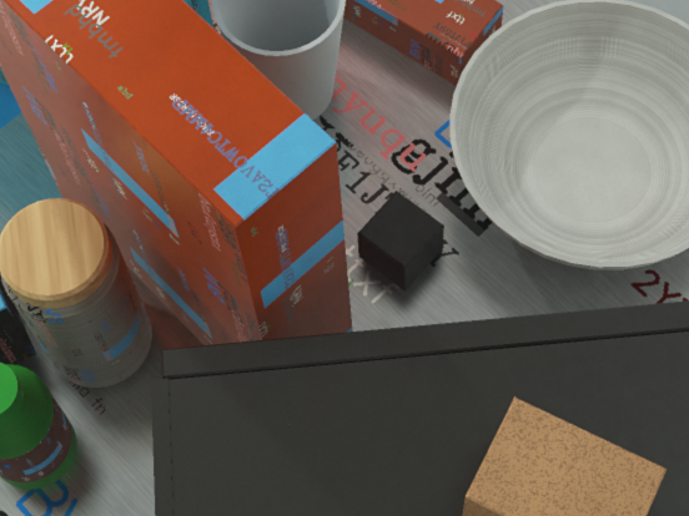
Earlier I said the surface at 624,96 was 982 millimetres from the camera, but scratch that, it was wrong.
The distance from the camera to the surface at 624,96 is 927 millimetres.
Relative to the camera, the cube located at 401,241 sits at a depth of 865 millimetres.
